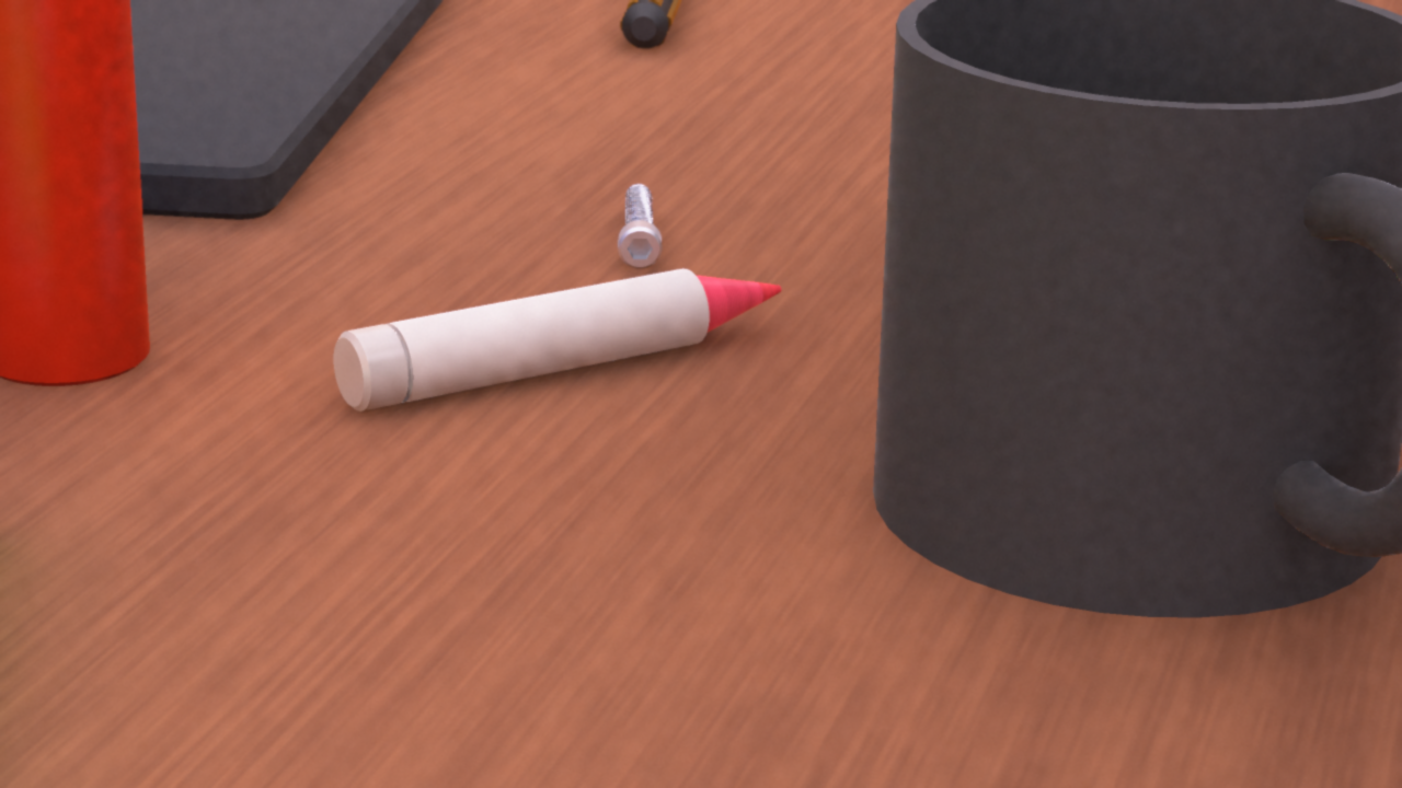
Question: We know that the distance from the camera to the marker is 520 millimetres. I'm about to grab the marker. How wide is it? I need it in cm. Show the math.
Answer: Depth = 52.0 cm (given)
Opposite edges: (550, 293), (565, 369)
Apparent size = √((565 − 550)² + (369 − 293)²) = 77 px
Focal length ≈ 2740 px
True size = depth × apparent size / focal length = 52.0 × 77 / 2740 = 1.5 cm
